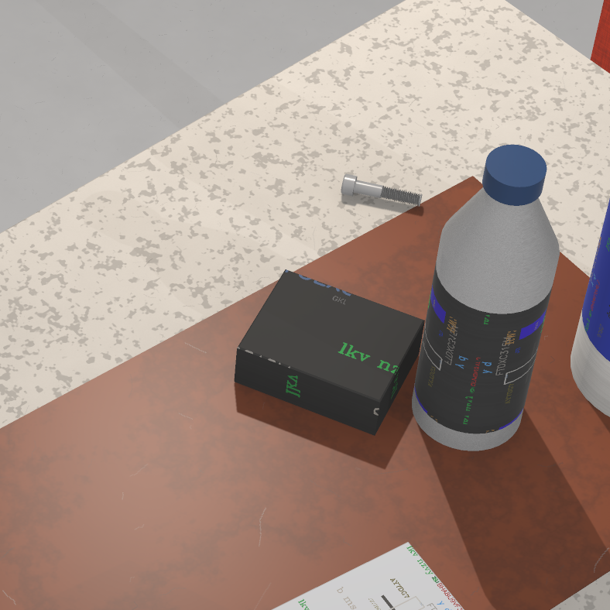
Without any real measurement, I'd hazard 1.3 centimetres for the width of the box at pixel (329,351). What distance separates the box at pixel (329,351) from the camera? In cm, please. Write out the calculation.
Actual span ≈ 8.8 cm
Edge pixels: (253, 322), (404, 379)
Apparent span = √((404 − 253)² + (379 − 322)²) = 161 px
Focal length ≈ 2290 px
Distance = focal length × actual span ÷ apparent span = 2290 × 8.8 ÷ 161 = 125.2 cm
